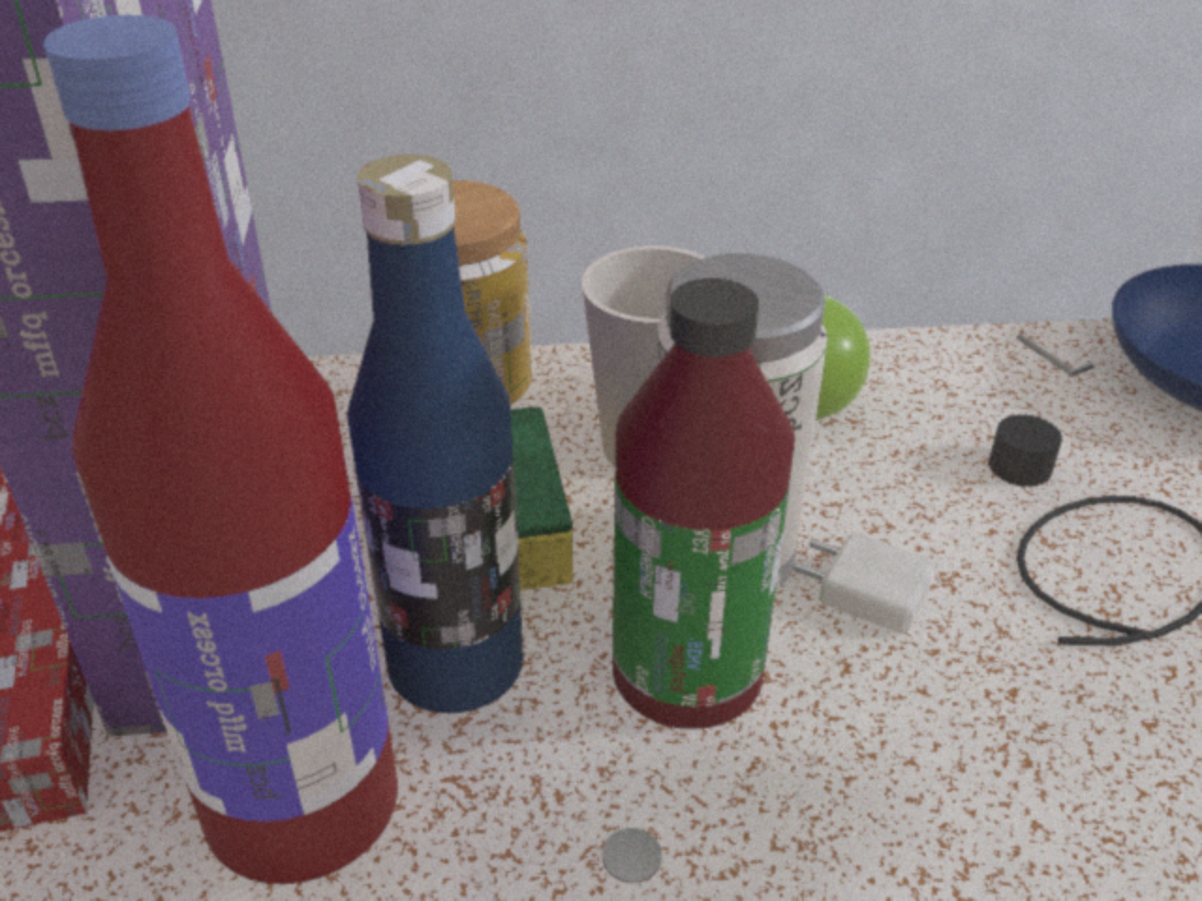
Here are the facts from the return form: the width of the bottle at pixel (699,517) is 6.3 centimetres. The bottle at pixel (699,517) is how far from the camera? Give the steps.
Physical size = 6.3 cm (as stated)
Edge pixels: (615, 499), (785, 507)
Size in pixels = sqrt((785 - 615)**2 + (507 - 499)**2) = 170 px
Focal length ~ 1210 px
Depth = focal length * physical size / size in pixels = 1210 * 6.3 / 170 = 44.8 cm
